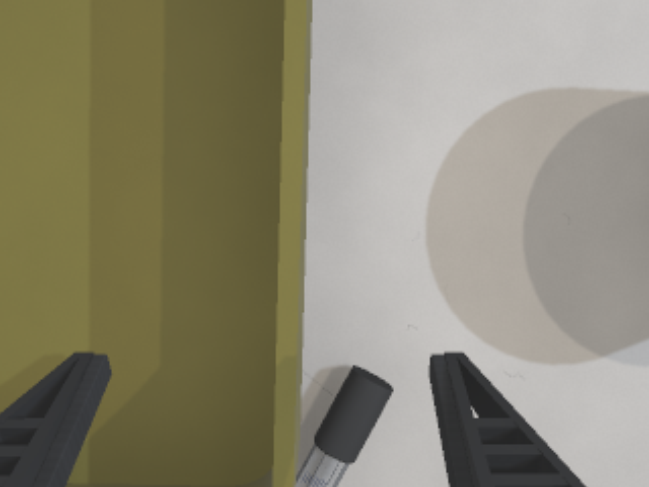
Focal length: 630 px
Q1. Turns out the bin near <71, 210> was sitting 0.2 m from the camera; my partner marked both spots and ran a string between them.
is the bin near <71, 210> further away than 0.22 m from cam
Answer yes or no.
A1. no

